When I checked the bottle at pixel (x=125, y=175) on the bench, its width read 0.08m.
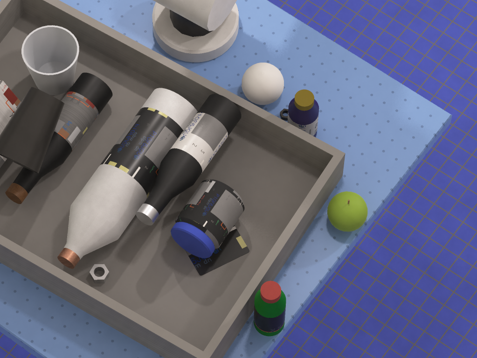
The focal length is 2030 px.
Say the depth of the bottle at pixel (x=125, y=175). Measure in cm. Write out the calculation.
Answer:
Actual size ≈ 8.0 cm, as given
Endpoints: (100, 164), (146, 198)
Size in pixels = √((146 − 100)² + (198 − 164)²) = 57 px
Depth = focal length × actual size / size in pixels = 2030 × 8.0 / 57 = 284.9 cm
